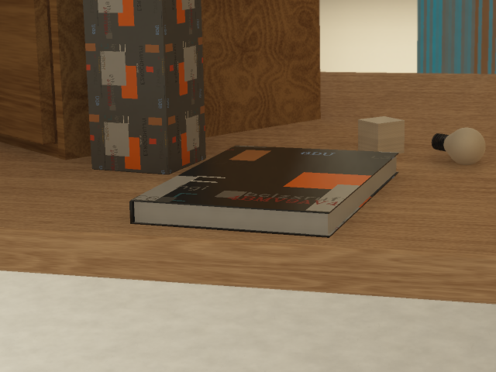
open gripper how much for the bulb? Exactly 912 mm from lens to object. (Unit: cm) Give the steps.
Distance = 91.2 cm (as stated)
Edges: (458, 129), (458, 163)
Apparent span = 163 - 129 = 34 px
Focal length: about 1140 px
Real span = distance * apparent span / focal length = 91.2 * 34 / 1140 = 2.7 cm
